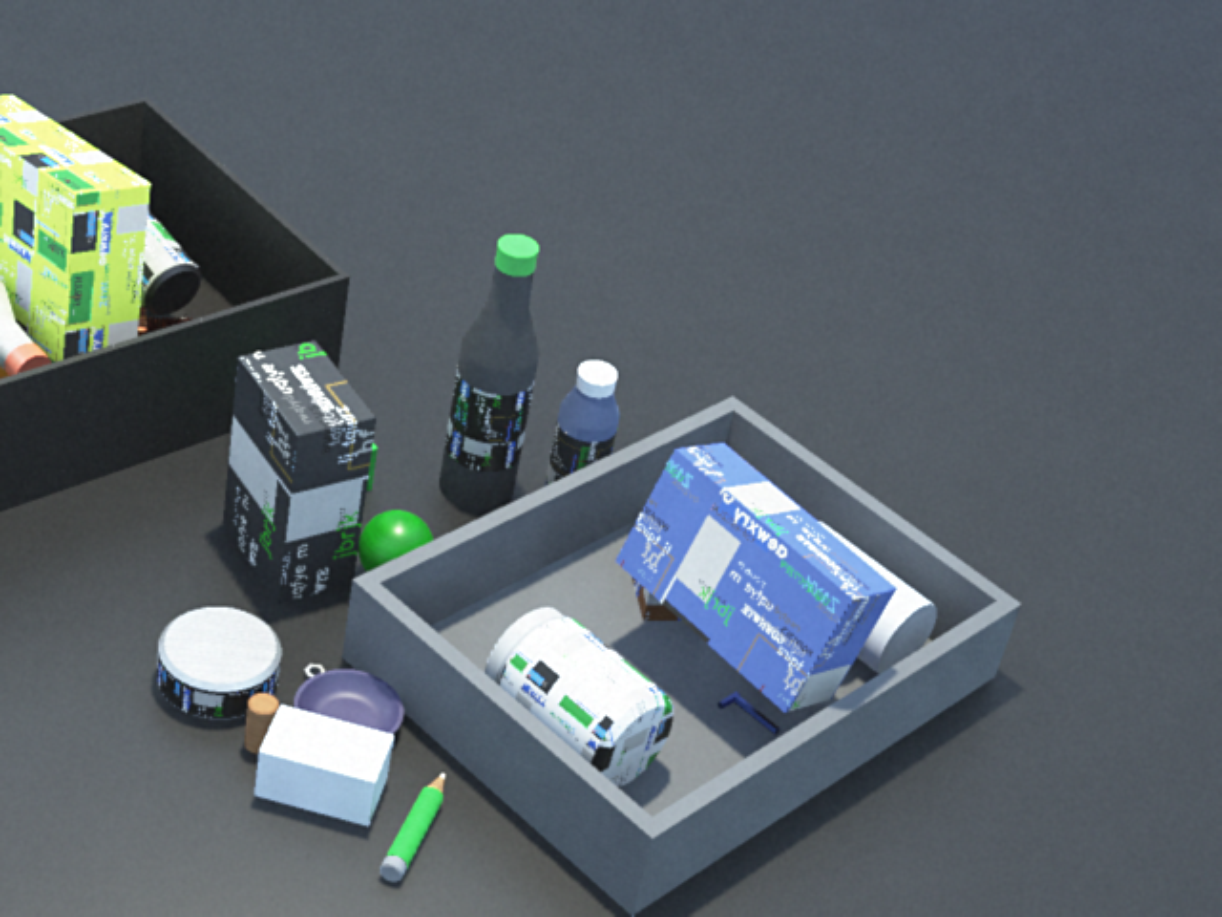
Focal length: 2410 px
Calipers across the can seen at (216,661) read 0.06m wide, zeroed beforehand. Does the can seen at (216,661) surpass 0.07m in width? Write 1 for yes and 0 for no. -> 0
